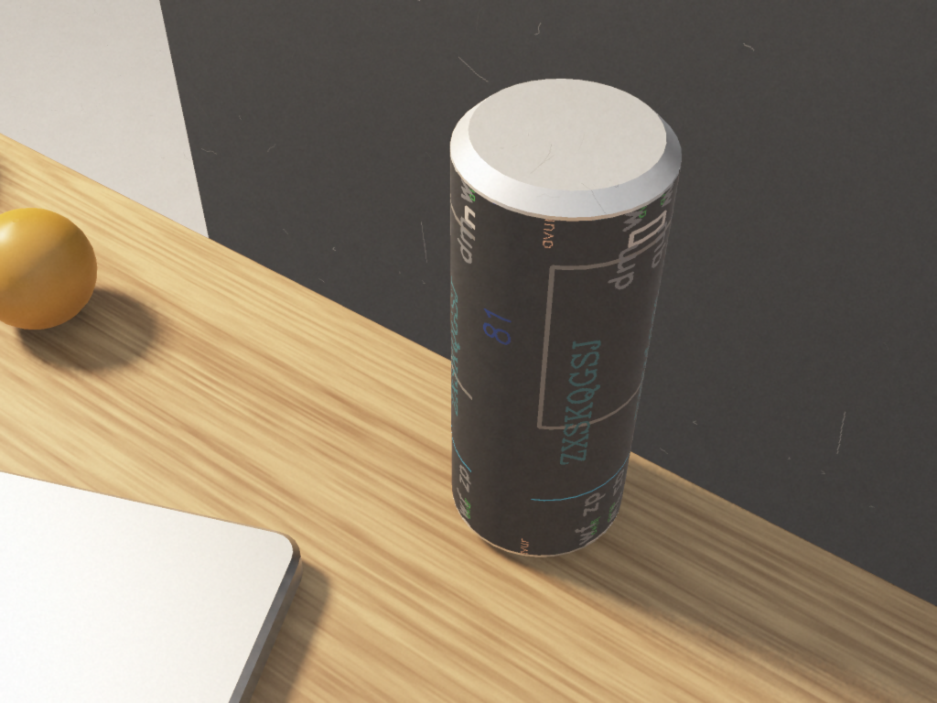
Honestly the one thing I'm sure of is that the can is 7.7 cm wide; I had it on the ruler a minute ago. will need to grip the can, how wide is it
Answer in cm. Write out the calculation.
Real size ~ 7.7 cm (as stated)
Answer: 7.7 cm
